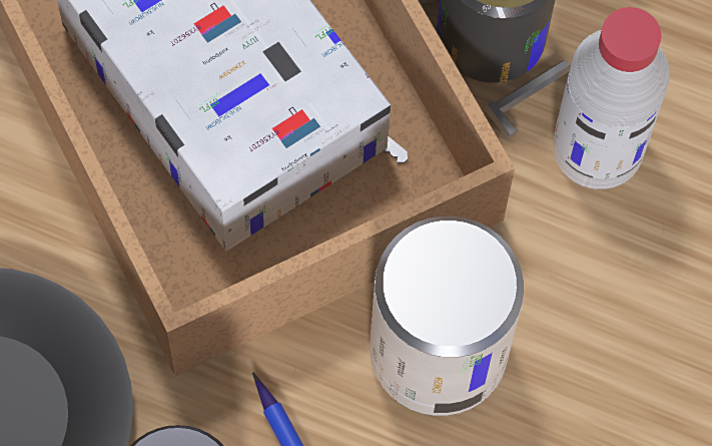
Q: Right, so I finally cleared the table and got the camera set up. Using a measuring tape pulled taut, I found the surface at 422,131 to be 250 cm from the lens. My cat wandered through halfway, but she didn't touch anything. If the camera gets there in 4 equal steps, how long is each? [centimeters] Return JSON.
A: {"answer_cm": 62.5}
